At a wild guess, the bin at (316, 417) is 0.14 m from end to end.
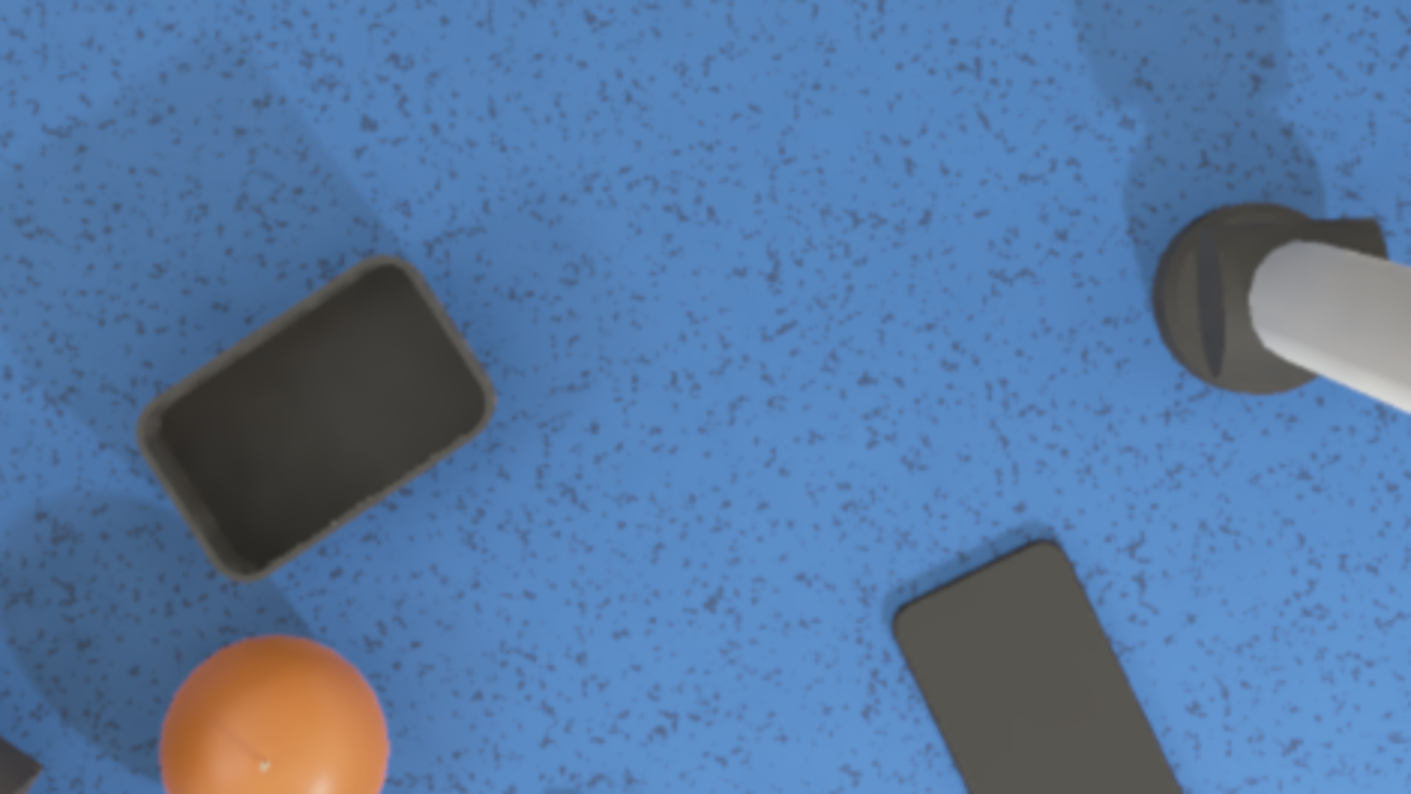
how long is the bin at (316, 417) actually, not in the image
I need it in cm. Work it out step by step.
Distance ≈ 131.1 cm
Opposite edges: (179, 508), (453, 325)
Size in pixels = √((453 − 179)² + (508 − 325)²) = 329 px
Focal length ≈ 3650 px
Physical size = distance × size in pixels / focal length = 131.1 × 329 / 3650 = 11.8 cm
